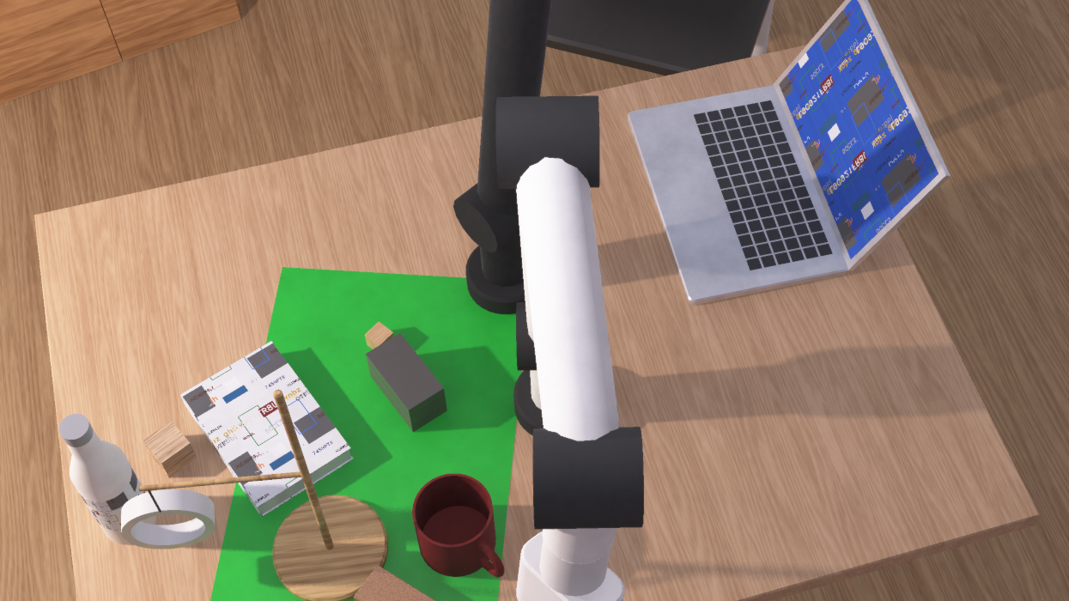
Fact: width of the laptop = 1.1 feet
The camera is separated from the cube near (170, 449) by 5.4 feet.
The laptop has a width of 1.1 feet.
